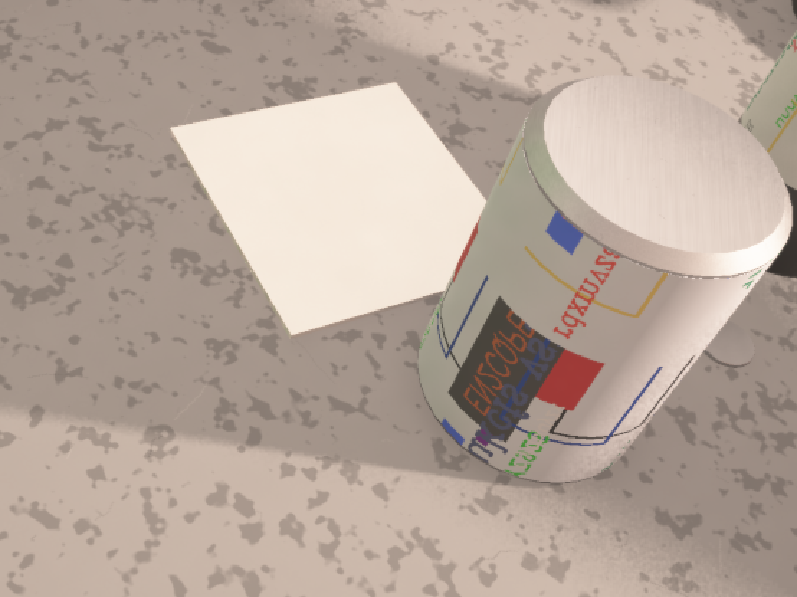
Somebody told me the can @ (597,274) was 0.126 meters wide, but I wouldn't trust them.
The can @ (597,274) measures 0.071 meters across.
